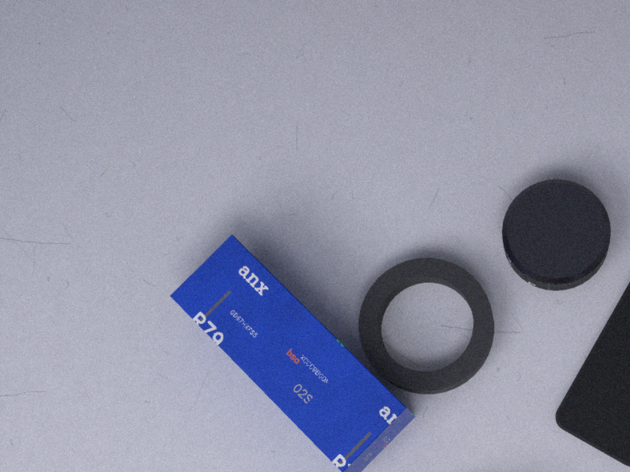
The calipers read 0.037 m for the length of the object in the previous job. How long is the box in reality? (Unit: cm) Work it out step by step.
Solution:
Depth ≈ 103.5 cm
Edge pixels: (200, 266), (383, 448)
Apparent span = √((383 − 200)² + (448 − 266)²) = 258 px
Focal length ≈ 1330 px
Actual span = depth × apparent span ÷ focal length = 103.5 × 258 ÷ 1330 = 20.1 cm
